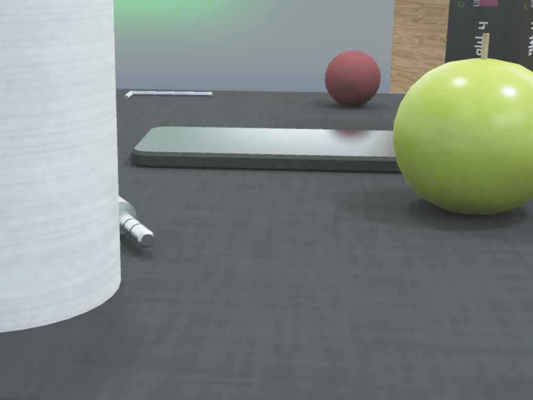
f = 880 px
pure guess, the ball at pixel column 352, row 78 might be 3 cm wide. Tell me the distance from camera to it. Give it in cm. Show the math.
Physical size ≈ 3.9 cm
Opposite edges: (325, 78), (380, 78)
Size in the image = 380 − 325 = 55 px
Depth = focal length × physical size ÷ size in the image = 880 × 3.9 ÷ 55 = 62.4 cm
